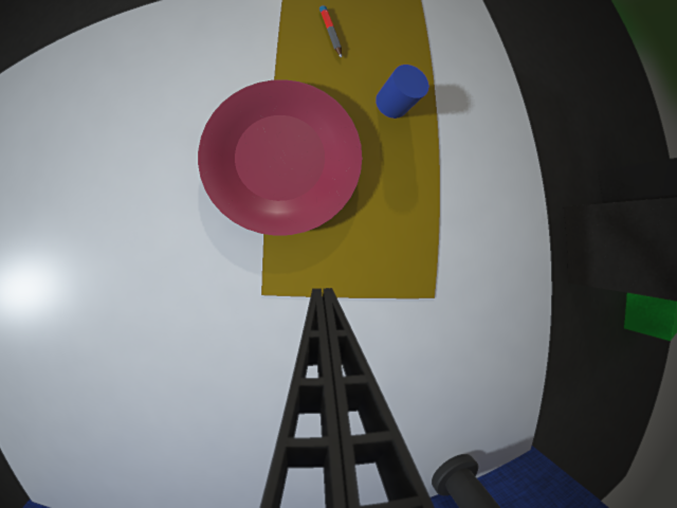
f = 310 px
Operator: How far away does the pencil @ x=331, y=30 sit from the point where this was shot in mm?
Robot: That's 351 mm.
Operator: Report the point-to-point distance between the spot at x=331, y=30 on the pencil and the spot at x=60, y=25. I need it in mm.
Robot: Around 2019 mm.
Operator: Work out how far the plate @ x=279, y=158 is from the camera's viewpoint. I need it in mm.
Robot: Its depth is about 352 mm.
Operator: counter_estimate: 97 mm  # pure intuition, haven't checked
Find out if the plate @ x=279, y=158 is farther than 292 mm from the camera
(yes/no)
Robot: Yes.
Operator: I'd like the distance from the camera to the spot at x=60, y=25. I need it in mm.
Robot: Estimated at 906 mm.
